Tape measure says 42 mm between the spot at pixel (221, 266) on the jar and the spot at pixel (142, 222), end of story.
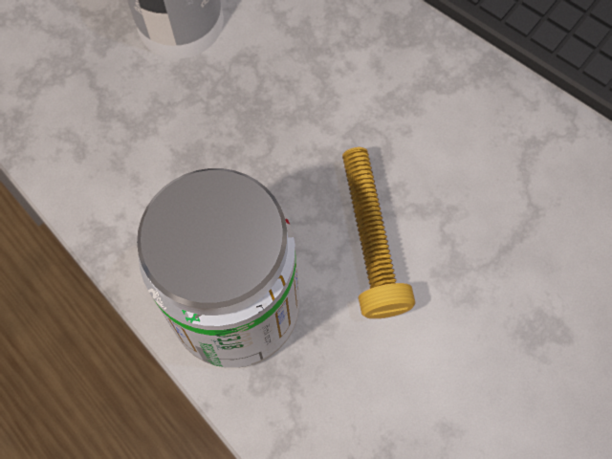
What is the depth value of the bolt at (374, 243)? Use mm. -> Roughly 480 mm.
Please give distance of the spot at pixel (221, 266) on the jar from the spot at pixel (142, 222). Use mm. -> 42 mm.
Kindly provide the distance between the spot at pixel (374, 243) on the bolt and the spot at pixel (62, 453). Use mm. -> Roughly 981 mm.
